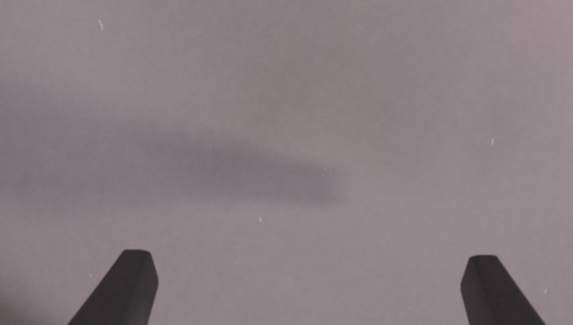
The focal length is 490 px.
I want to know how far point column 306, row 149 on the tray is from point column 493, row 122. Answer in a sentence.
From point column 306, row 149 on the tray to point column 493, row 122 it is 43 millimetres.
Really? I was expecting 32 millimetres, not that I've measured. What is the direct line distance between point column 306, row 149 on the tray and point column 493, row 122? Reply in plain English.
Straight-line distance, point column 306, row 149 on the tray to point column 493, row 122: 43 millimetres.
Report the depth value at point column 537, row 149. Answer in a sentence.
The distance between the lens and point column 537, row 149 is 111 millimetres.
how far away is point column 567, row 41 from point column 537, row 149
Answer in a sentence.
In the real scene, point column 537, row 149 and point column 567, row 41 are separated by 27 millimetres, point to point.
